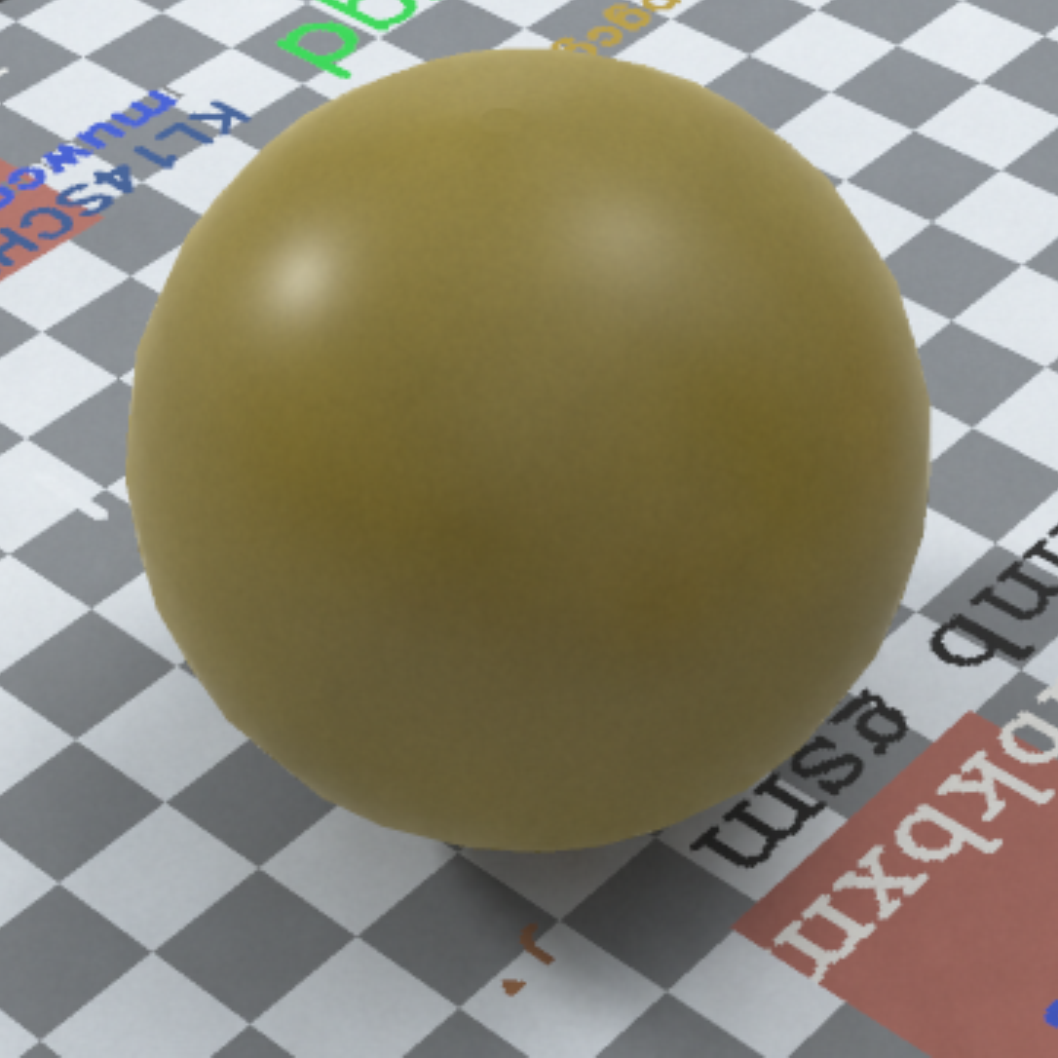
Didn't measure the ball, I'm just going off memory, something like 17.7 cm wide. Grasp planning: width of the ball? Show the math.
Depth ≈ 28.4 cm
Opposite edges: (217, 196), (839, 701)
Apparent span = √((839 - 217)² + (701 - 196)²) = 801 px
Focal length ≈ 3270 px
True span = depth · apparent span / focal length = 28.4 · 801 / 3270 = 7.0 cm
